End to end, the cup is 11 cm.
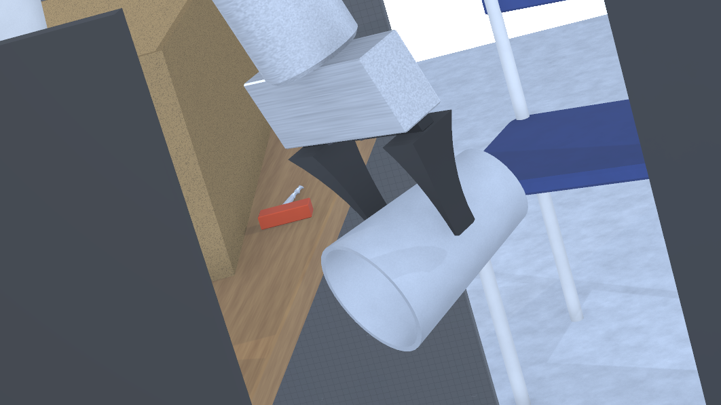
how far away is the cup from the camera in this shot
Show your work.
Real span ≈ 11.0 cm (from the question)
Opposite edges: (354, 319), (489, 154)
Span in pixels = √((489 - 354)² + (319 - 154)²) = 213 px
Focal length ≈ 1630 px
Depth = focal length × real span / span in pixels = 1630 × 11.0 / 213 = 84.2 cm
